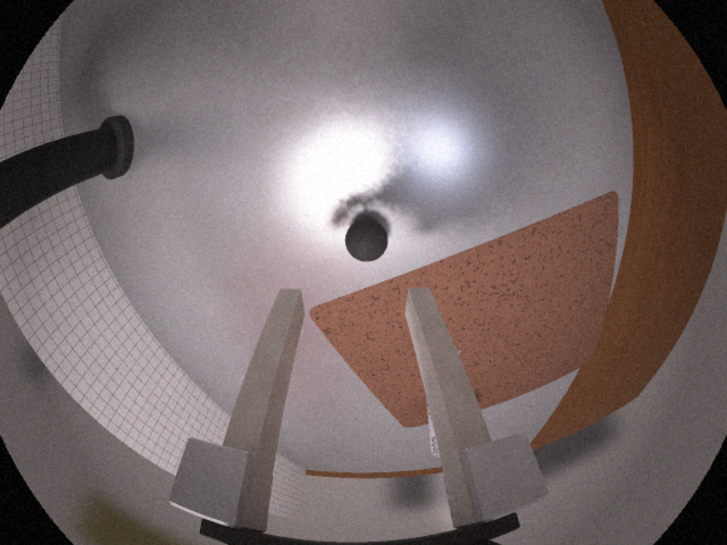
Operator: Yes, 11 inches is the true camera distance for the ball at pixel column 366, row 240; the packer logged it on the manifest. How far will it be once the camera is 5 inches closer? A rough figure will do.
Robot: 6 inches
